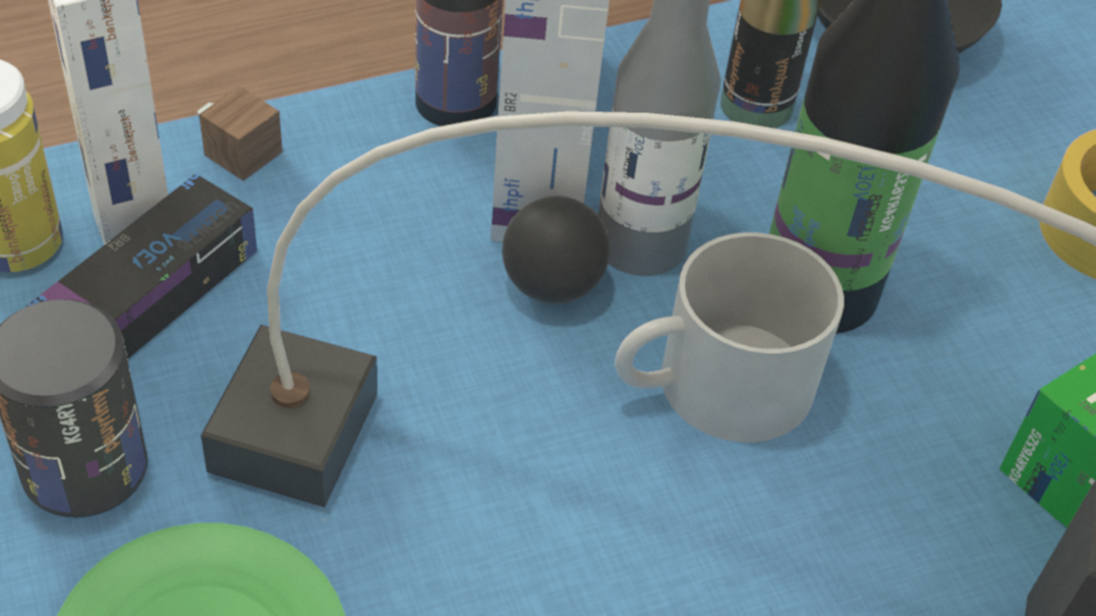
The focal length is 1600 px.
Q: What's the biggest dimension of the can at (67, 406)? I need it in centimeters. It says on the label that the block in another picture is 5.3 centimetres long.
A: Estimated 12.5 centimetres.
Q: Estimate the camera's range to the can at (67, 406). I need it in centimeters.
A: It's about 83 centimetres away.
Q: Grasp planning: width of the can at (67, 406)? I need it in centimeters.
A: Somewhere near 7.1 centimetres.
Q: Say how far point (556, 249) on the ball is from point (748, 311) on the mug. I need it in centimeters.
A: Just about 12.7 centimetres.
